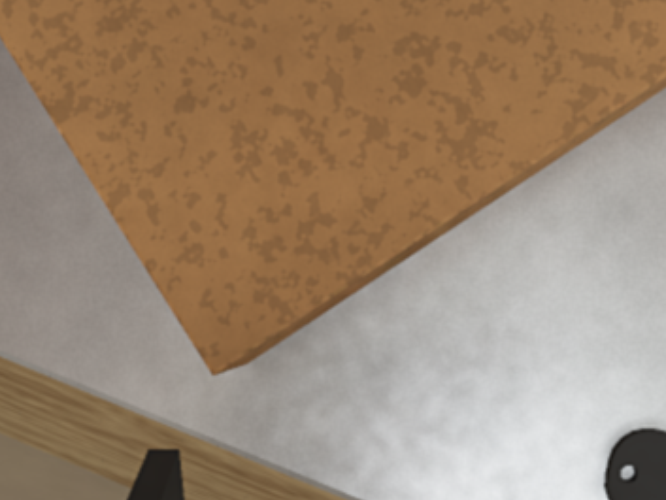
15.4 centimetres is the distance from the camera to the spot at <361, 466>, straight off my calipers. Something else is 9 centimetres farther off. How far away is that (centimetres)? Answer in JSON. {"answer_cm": 24.4}
